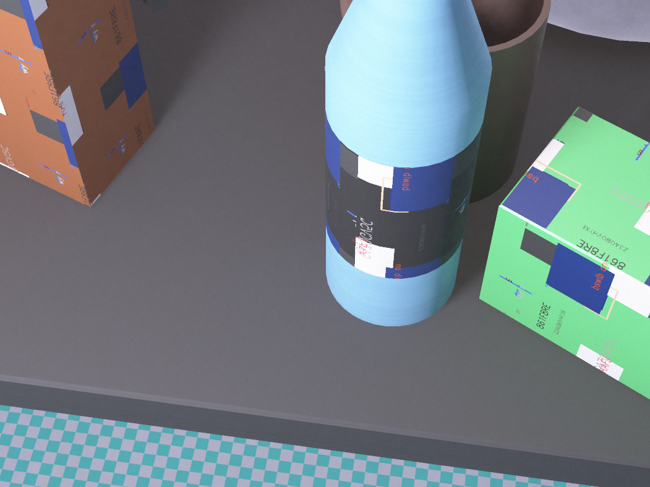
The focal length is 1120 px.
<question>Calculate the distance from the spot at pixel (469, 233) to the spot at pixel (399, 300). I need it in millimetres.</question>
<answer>66</answer>
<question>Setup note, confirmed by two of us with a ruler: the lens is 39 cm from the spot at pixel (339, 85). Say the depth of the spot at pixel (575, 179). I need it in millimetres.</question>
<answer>452</answer>
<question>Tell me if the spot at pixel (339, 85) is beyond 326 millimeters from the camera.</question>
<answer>yes</answer>
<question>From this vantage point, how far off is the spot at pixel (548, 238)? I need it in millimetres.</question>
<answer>440</answer>
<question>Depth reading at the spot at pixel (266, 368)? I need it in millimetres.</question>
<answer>486</answer>
